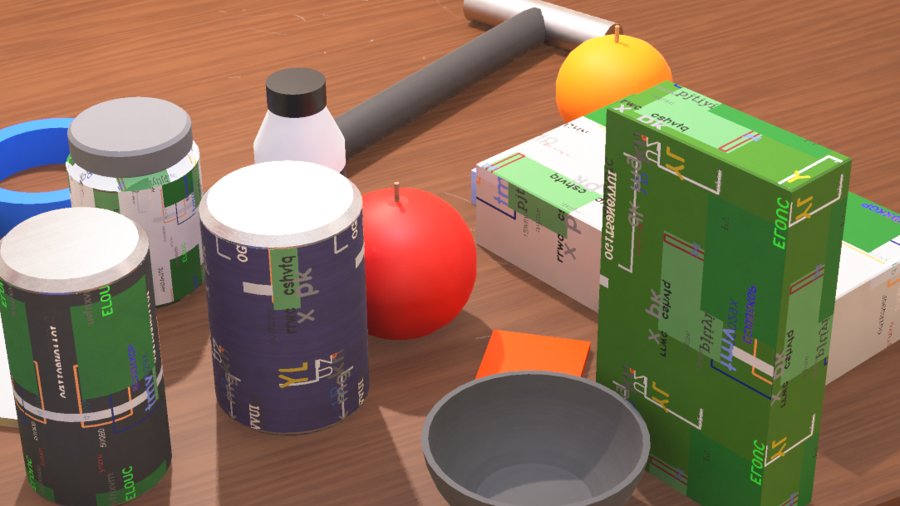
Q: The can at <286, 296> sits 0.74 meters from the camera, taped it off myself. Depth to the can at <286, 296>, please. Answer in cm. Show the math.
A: Depth ≈ 74.0 cm, as given
No estimate is needed, so the answer is 74.0 cm.
